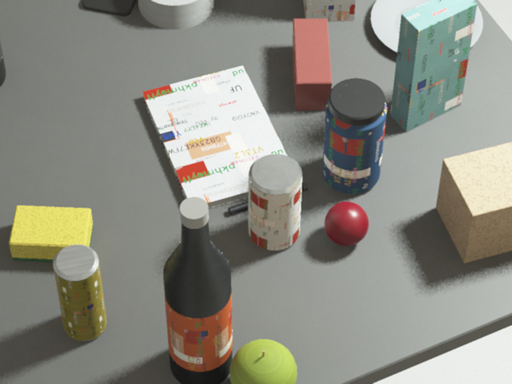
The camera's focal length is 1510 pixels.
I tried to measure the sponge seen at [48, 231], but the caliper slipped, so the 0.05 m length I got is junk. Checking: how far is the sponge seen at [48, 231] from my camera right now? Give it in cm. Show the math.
True size ≈ 10.0 cm
Endpoints: (11, 232), (91, 236)
Apparent size = √((91 − 11)² + (236 − 232)²) = 80 px
Distance from the camera = focal length × true size / apparent size = 1510 × 10.0 / 80 = 188.8 cm
